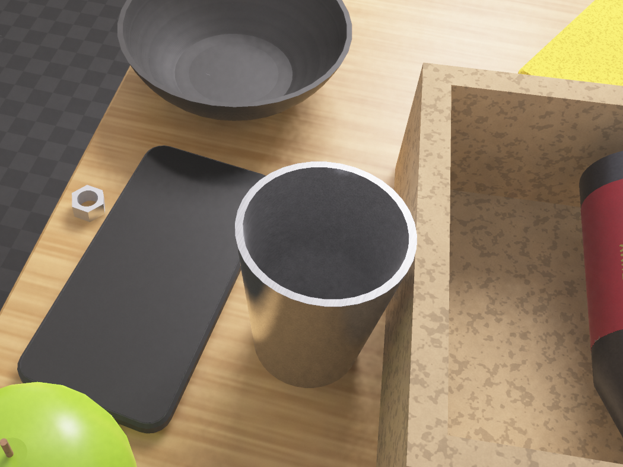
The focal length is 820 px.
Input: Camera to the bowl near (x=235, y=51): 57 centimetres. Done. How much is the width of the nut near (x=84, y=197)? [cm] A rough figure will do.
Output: Approx. 2 centimetres
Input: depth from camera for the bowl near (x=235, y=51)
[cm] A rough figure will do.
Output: 57 centimetres
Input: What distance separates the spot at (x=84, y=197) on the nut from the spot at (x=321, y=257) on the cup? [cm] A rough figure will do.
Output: Approx. 15 centimetres
